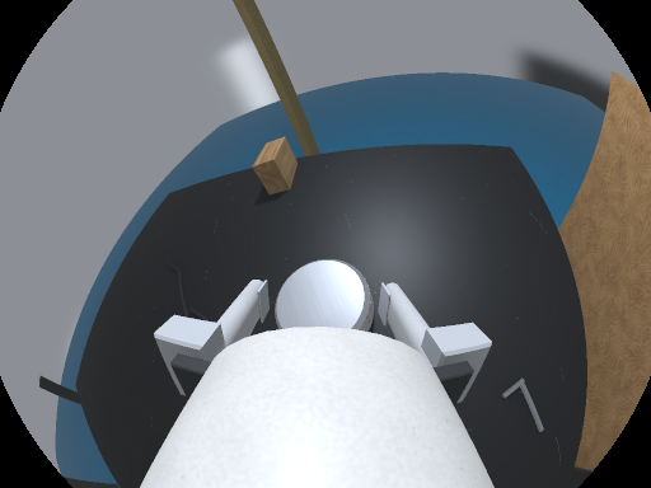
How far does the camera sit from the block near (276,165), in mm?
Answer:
317 mm
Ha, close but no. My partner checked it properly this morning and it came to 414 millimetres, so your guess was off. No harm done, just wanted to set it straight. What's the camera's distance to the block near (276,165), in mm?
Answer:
414 mm
